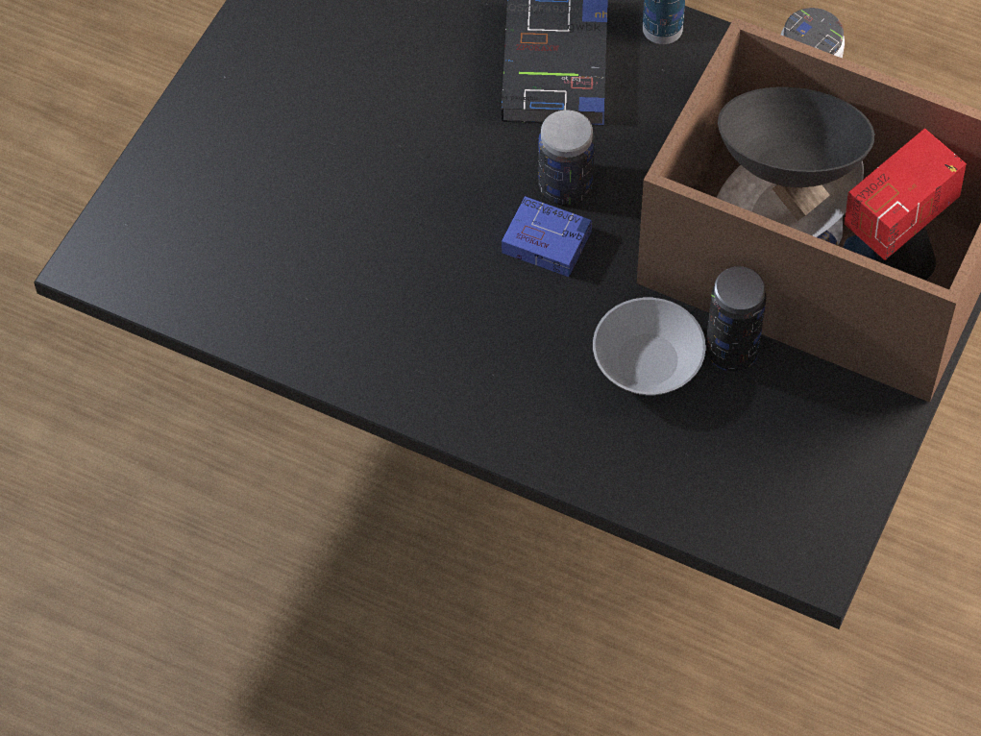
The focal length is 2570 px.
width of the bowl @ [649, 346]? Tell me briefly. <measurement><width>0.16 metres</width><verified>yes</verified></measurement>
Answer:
0.16 metres
